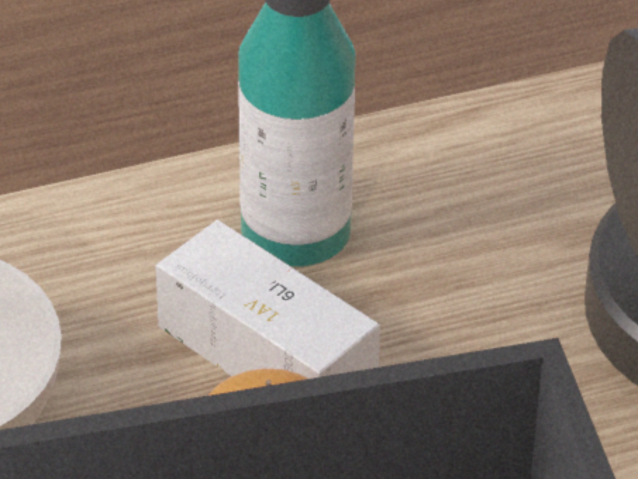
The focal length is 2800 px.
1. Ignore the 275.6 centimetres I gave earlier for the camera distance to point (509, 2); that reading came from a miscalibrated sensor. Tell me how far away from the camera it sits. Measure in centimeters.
260.4 centimetres.
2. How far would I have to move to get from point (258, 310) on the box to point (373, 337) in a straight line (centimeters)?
5.3 centimetres.
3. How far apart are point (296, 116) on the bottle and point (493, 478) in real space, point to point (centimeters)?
28.6 centimetres.
